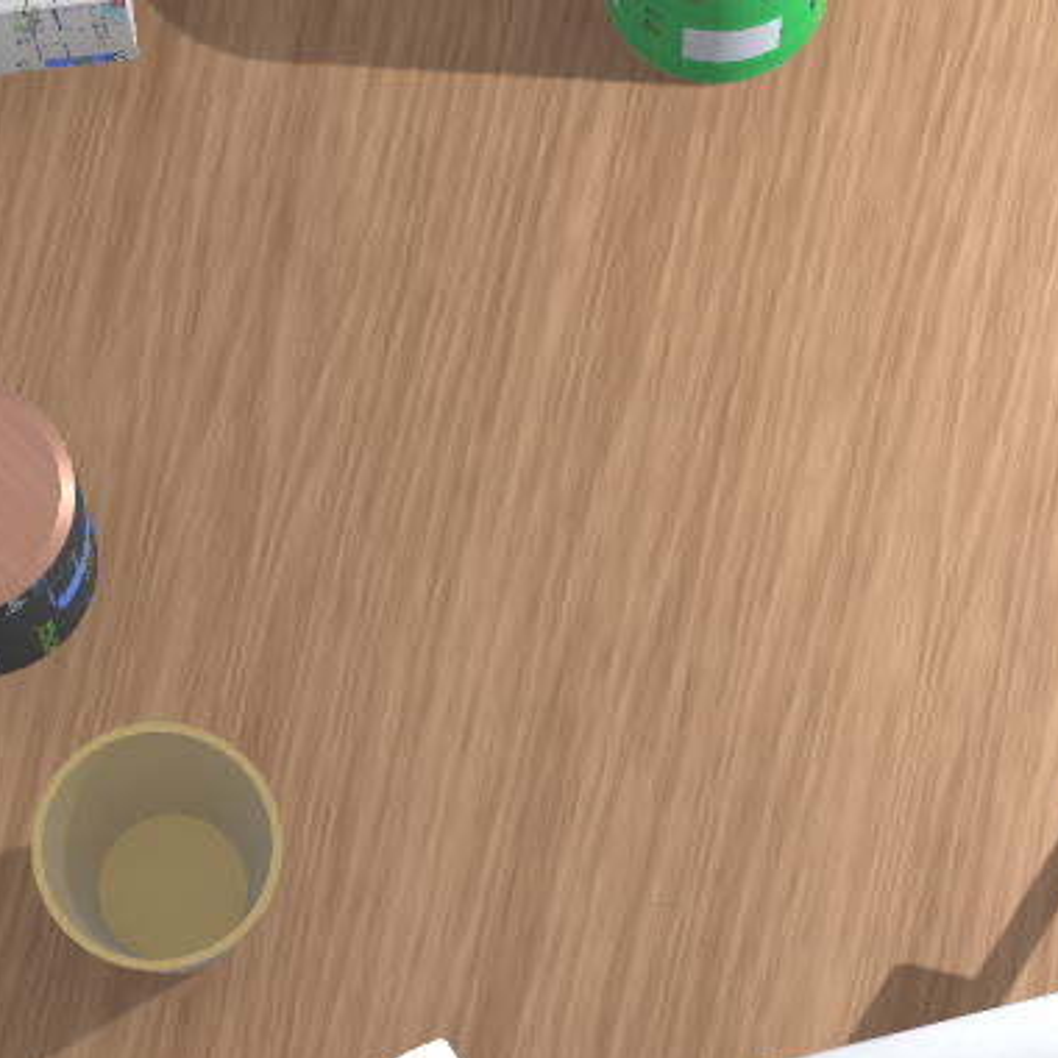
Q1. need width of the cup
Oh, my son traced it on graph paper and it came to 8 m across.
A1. That 8 m doesn't fit this picture. I'd estimate 8 cm.

